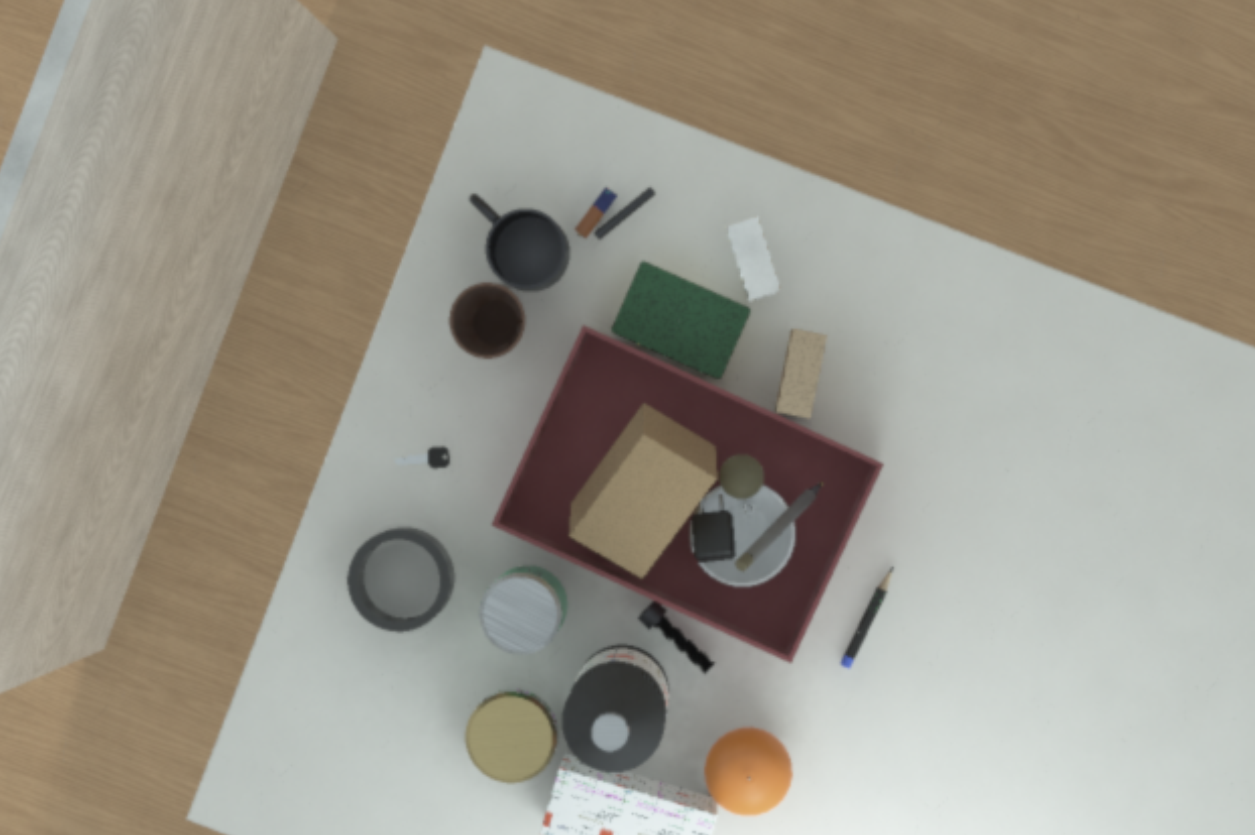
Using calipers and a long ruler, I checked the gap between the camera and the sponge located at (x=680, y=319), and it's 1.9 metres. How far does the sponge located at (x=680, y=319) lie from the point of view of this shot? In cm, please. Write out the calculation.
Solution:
Depth = 190.0 cm (from the question)
There's nothing to calculate: the depth is 190.0 cm.
